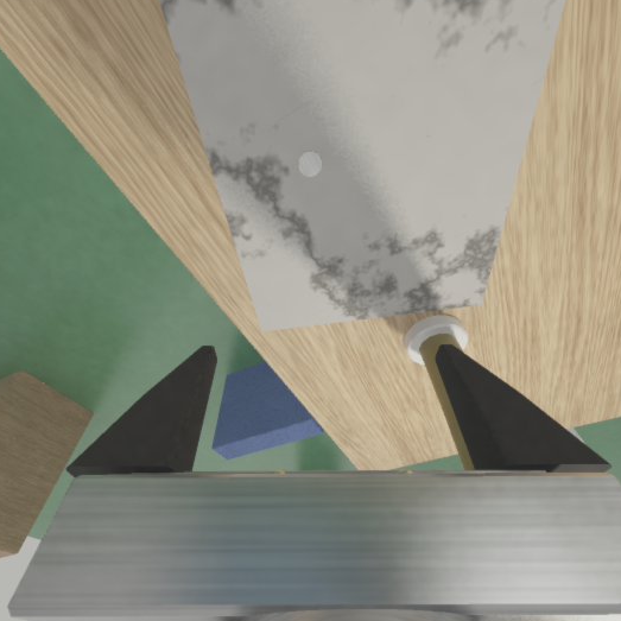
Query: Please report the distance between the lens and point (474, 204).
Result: Maybe 37.5 cm.
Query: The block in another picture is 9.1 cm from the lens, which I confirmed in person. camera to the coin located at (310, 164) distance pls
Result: Maybe 33.7 cm.
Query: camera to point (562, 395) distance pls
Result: About 62.6 cm from the camera.
